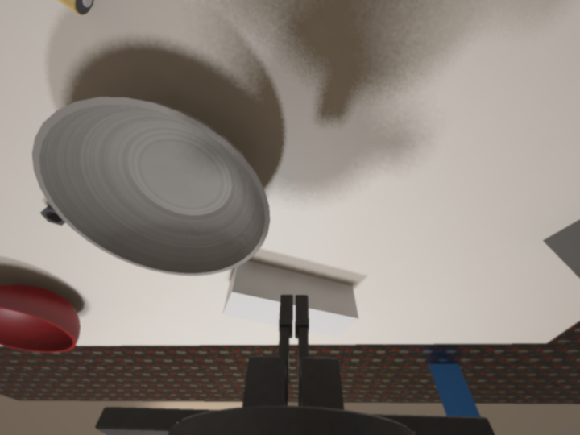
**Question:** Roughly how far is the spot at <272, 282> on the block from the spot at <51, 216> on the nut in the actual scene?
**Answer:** I'd say 18.4 cm.

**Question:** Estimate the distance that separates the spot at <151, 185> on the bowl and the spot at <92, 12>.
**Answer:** 9.6 cm

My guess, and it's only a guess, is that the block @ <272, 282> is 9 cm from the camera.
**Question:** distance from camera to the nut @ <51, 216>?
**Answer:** Estimated at 20 cm.

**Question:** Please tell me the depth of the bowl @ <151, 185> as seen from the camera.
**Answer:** The bowl @ <151, 185> sits about 18.1 cm away.

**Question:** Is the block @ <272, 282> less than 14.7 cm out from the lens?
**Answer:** no

